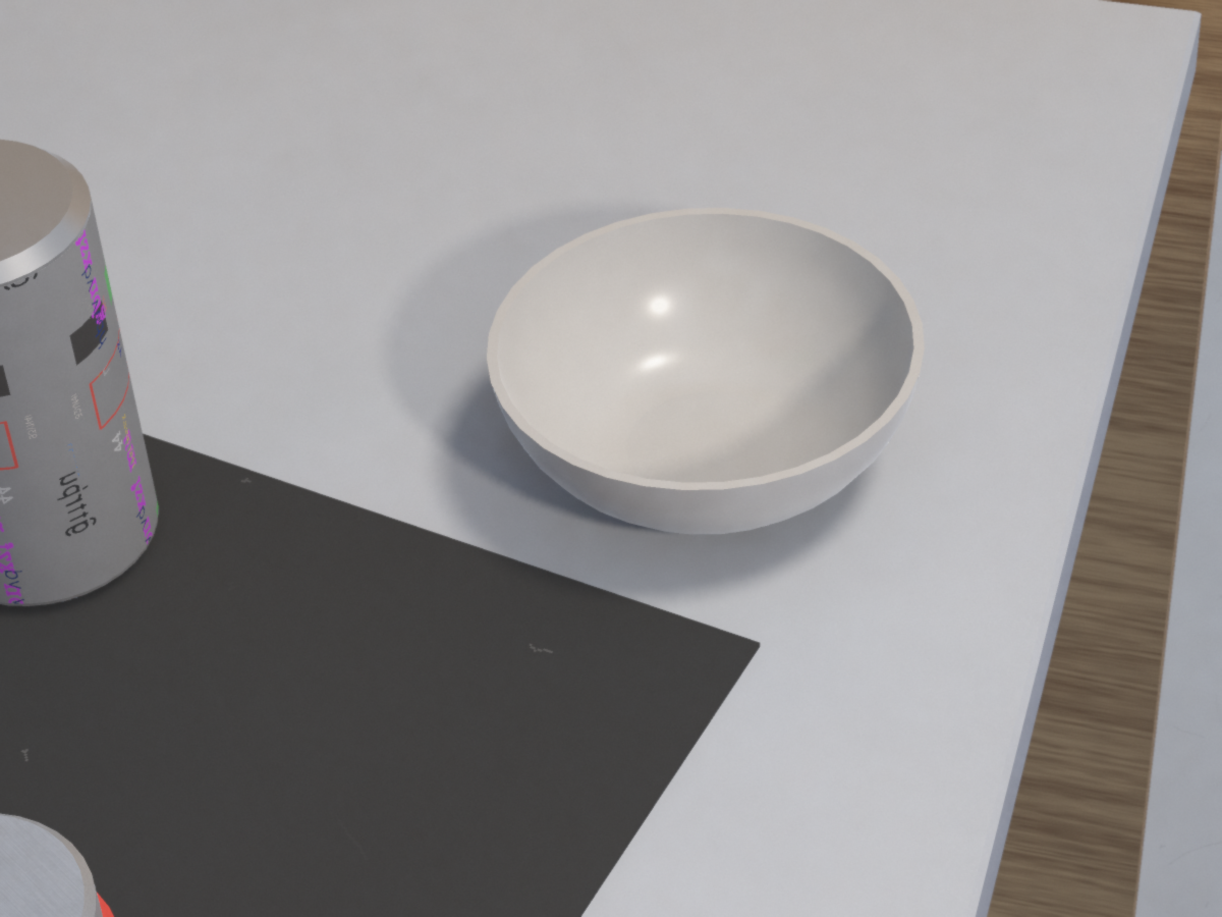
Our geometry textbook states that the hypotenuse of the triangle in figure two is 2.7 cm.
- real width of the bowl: 12.2 cm
